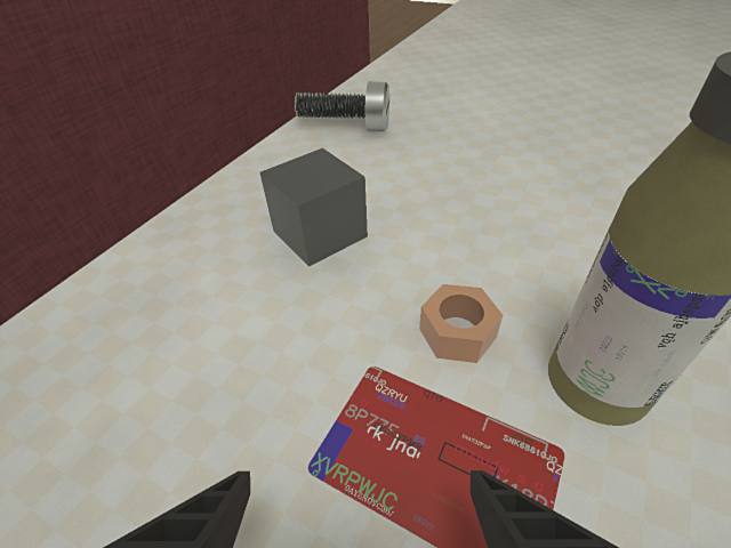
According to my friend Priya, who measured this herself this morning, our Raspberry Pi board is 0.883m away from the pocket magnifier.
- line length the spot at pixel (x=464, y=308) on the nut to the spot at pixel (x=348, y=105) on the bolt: 0.217m.
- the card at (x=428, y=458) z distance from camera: 0.167m.
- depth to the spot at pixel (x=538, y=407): 0.182m.
